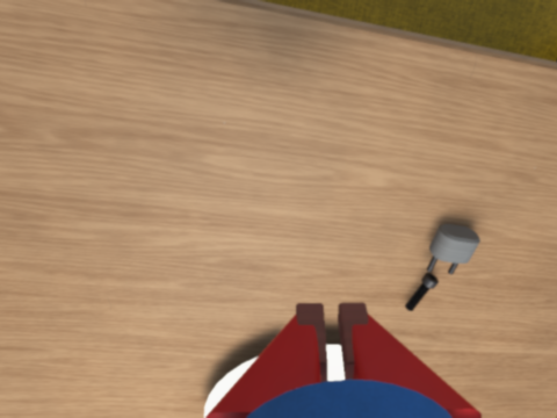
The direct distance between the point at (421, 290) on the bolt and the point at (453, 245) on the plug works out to 2.3 inches.
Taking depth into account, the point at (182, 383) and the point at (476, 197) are 12.2 inches apart.
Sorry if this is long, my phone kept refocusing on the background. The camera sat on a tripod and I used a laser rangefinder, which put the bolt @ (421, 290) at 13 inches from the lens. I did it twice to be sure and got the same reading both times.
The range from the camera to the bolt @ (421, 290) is 13 inches.
